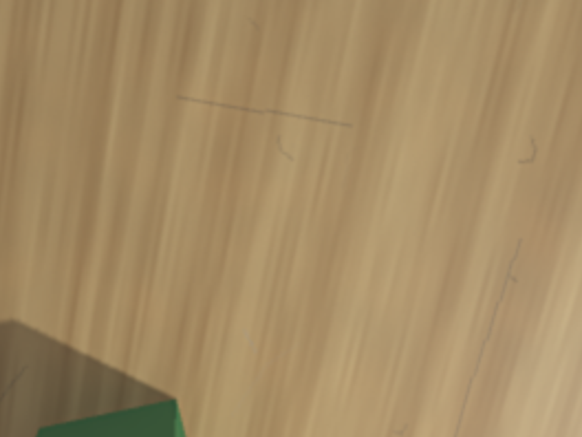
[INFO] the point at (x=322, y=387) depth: 246 millimetres
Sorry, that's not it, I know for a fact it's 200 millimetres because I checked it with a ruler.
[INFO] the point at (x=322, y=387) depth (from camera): 200 millimetres
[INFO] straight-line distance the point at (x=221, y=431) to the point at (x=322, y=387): 24 millimetres
